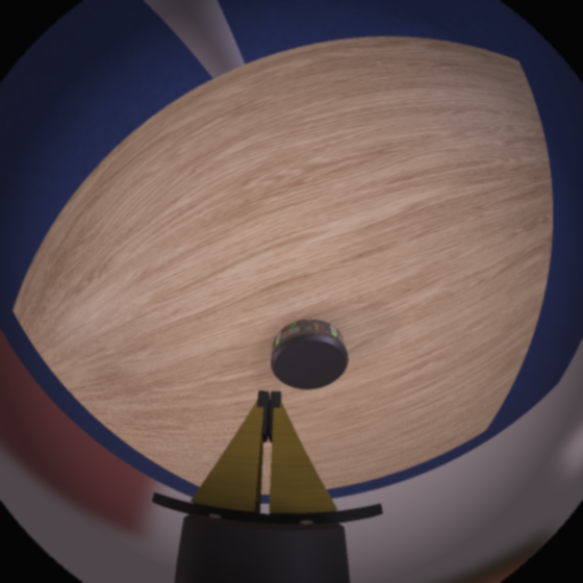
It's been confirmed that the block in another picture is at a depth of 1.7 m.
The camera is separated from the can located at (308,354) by 0.219 m.
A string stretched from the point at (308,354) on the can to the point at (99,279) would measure 0.283 m.
